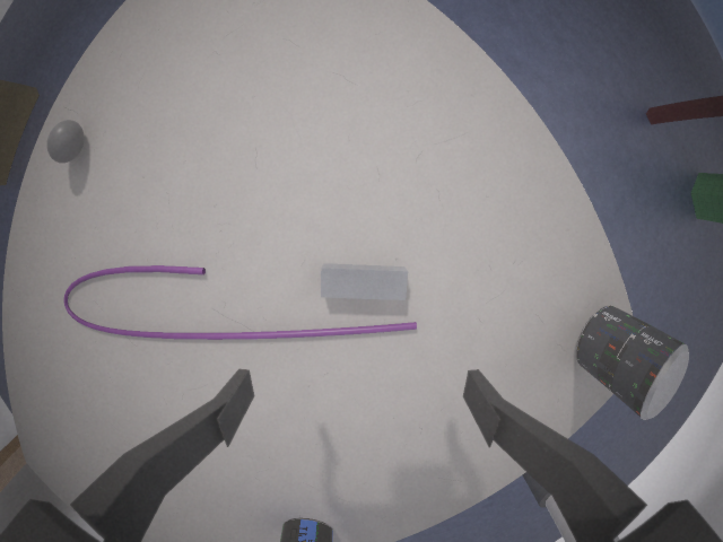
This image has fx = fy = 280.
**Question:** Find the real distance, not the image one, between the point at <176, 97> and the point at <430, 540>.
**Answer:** The vector from the point at <176, 97> to the point at <430, 540> has a length of 100.3 in.

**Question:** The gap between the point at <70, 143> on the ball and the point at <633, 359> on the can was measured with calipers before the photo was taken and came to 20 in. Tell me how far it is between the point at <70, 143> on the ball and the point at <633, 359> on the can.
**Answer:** Between the point at <70, 143> on the ball and the point at <633, 359> on the can, the distance is 20 in.

